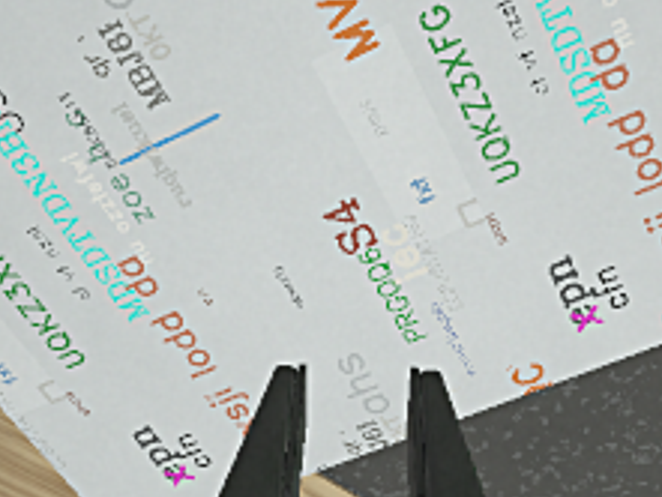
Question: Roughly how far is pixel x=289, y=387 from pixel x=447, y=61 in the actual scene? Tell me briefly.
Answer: Around 12.9 cm.

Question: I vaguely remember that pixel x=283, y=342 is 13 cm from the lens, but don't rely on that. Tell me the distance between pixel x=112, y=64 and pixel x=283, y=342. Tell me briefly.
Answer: approx 10.1 cm

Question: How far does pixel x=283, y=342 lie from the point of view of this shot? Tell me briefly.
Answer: Estimated at 28.7 cm.

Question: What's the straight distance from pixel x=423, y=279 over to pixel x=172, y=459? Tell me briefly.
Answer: roughly 11.3 cm

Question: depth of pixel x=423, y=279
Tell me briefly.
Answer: Close to 27.2 cm.

